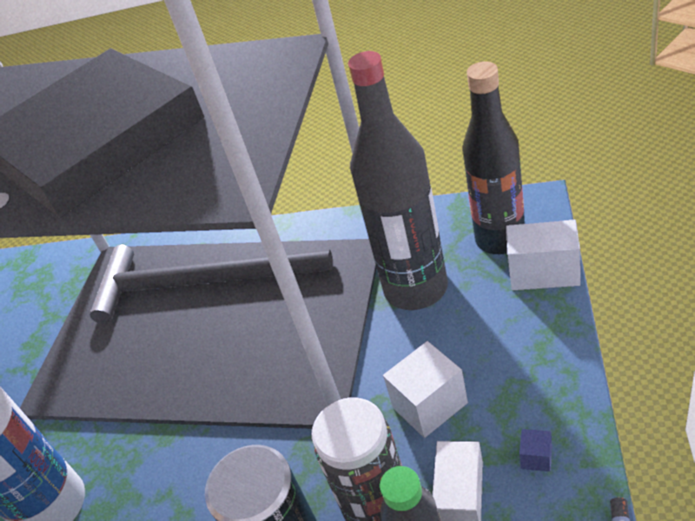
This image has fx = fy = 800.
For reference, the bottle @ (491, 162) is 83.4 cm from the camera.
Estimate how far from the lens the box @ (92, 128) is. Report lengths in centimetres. 68.5
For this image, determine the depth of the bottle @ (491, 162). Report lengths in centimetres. 83.4
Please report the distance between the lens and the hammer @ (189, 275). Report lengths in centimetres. 97.3
